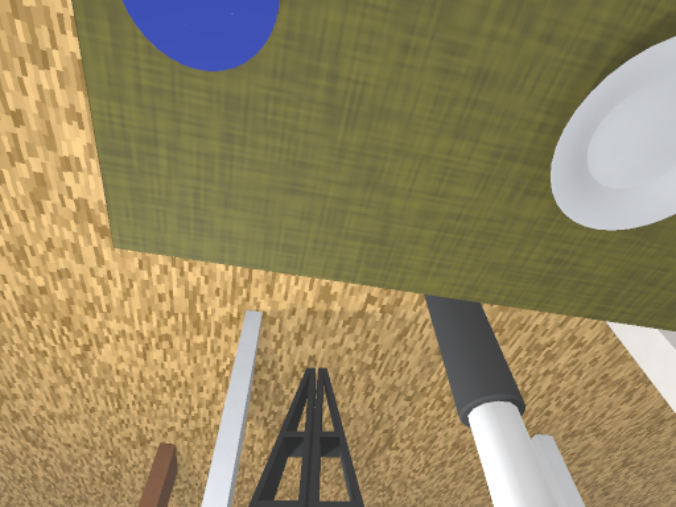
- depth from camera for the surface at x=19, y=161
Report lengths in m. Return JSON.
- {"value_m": 1.064}
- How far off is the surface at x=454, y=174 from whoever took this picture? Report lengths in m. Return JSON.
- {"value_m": 0.326}
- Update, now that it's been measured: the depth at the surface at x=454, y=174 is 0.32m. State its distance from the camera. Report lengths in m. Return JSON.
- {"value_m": 0.32}
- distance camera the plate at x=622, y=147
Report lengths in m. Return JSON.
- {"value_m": 0.304}
